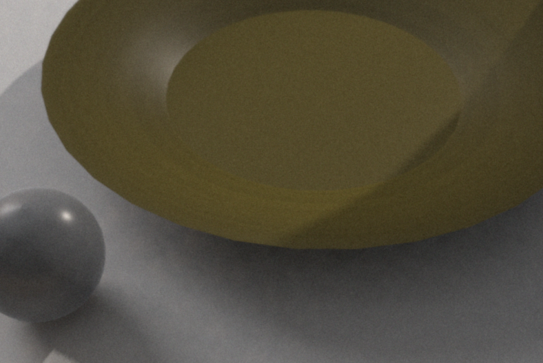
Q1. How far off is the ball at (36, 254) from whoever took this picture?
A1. 7 in

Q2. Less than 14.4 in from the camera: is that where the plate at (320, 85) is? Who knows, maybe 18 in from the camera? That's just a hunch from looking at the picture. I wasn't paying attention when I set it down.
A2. yes

